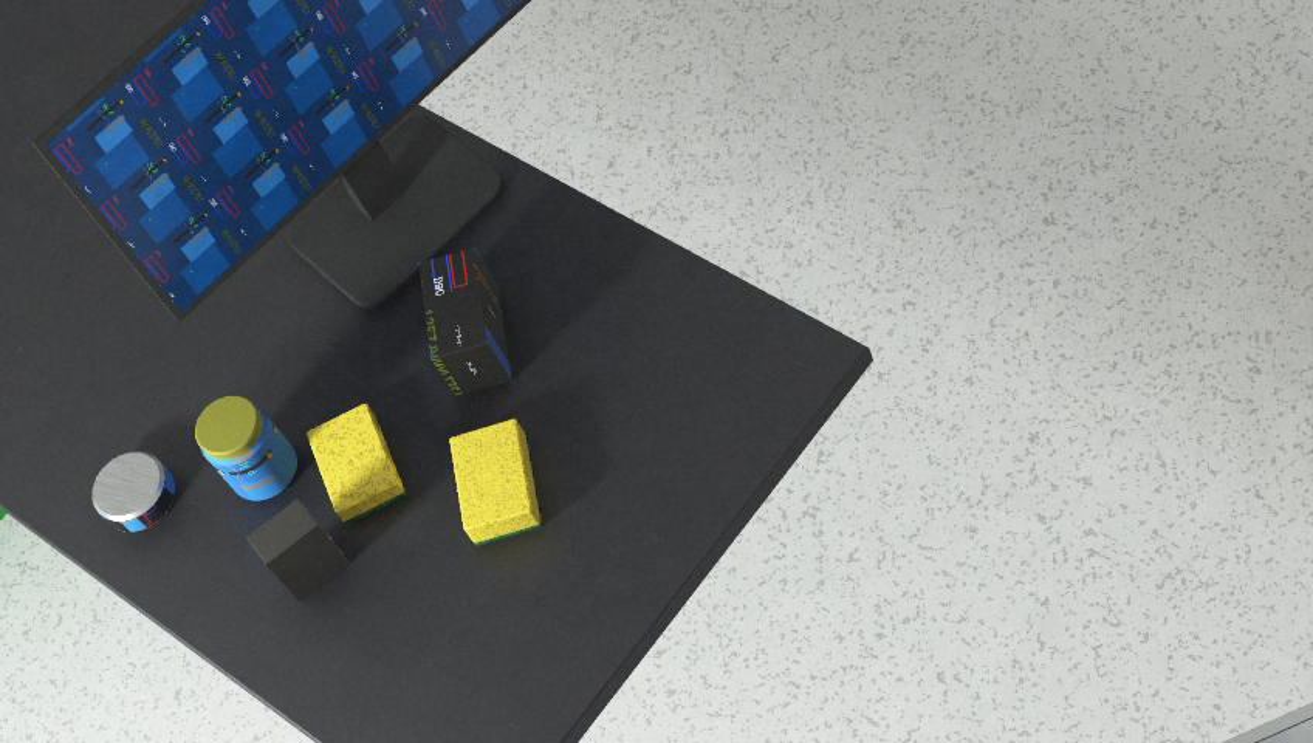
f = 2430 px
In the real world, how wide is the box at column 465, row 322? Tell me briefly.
I'd estimate 0.08 meters.
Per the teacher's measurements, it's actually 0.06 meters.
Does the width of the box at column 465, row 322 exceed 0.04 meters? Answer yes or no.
Yes
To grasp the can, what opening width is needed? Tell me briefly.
0.06 meters
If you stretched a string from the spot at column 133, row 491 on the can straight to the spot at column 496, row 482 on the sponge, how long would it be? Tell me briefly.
I get 0.31 meters.
